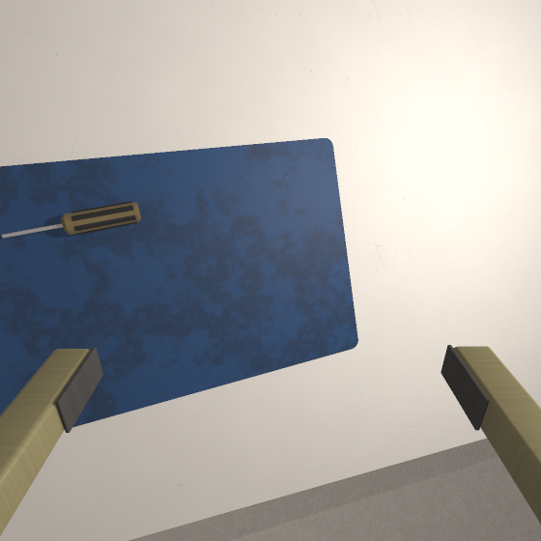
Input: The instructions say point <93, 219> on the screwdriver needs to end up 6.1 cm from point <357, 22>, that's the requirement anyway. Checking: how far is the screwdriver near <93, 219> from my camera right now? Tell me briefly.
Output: The camera is separated from the screwdriver near <93, 219> by 36.9 cm.
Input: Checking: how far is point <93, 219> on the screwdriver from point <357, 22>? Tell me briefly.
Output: Measured point to point, point <93, 219> on the screwdriver and point <357, 22> are 40.2 cm apart.
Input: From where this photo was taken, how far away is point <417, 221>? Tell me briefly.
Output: The depth of point <417, 221> is 51.7 cm.
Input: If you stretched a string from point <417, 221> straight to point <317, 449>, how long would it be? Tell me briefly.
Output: As the crow flies, point <417, 221> to point <317, 449> is 34.1 cm.
